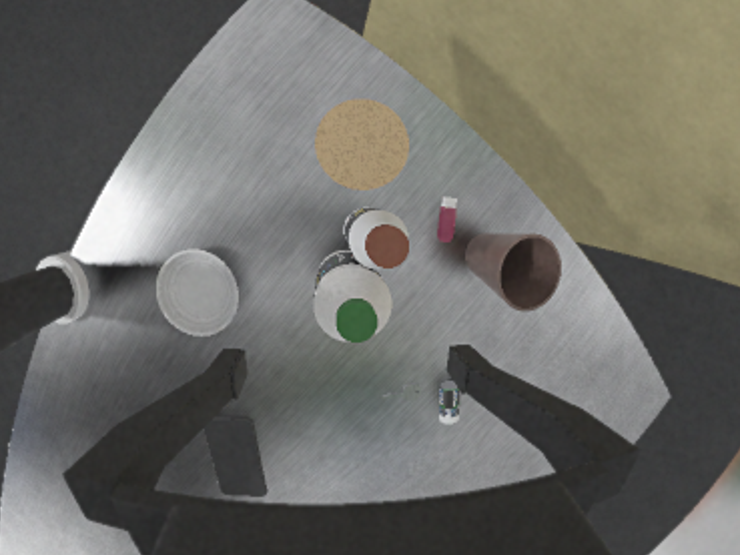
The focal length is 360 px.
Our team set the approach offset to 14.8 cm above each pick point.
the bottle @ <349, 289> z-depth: 27.4 cm.
